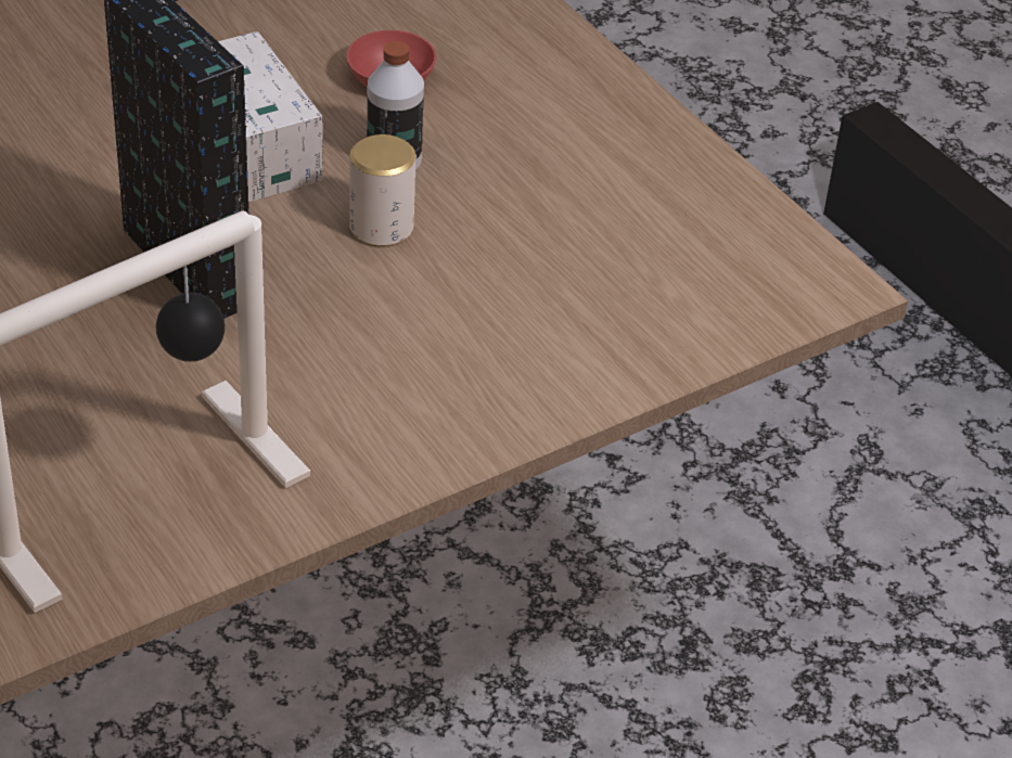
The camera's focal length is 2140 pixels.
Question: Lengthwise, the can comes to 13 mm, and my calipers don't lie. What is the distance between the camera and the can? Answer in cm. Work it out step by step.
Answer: 13 mm can't be right, so I'll go by the picture.
True size ≈ 12.6 cm
Opposite edges: (382, 135), (382, 245)
Apparent size = 245 - 135 = 110 px
Distance = focal length × true size / apparent size = 2140 × 12.6 / 110 = 245.1 cm
